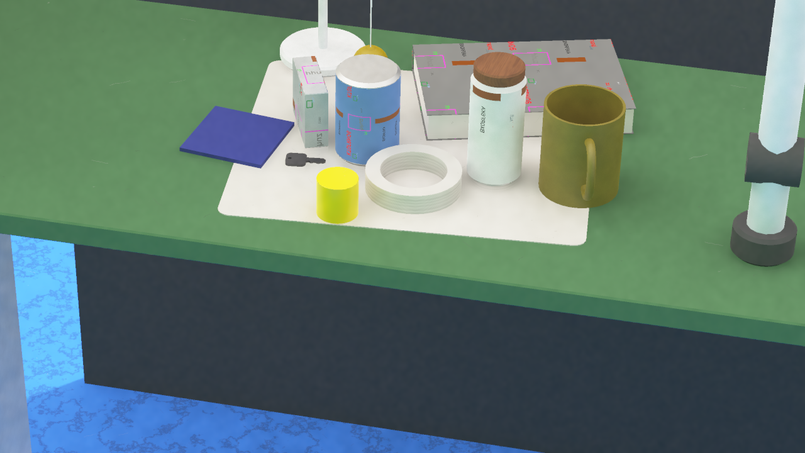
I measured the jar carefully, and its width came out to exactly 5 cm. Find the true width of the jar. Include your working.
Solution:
Actual size ≈ 5.0 cm (your figure)
No estimate is needed, so the answer is 5.0 cm.
